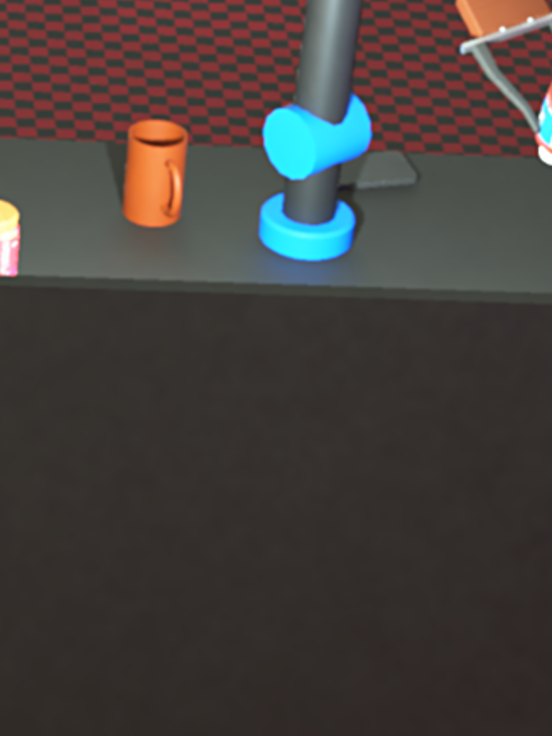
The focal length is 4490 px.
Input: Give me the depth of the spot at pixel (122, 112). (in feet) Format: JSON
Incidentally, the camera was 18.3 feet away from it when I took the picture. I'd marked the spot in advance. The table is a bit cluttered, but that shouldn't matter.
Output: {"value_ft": 18.3}
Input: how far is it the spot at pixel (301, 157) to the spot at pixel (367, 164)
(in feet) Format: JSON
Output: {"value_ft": 0.7}
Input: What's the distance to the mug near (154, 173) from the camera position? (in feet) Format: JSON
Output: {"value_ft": 13.9}
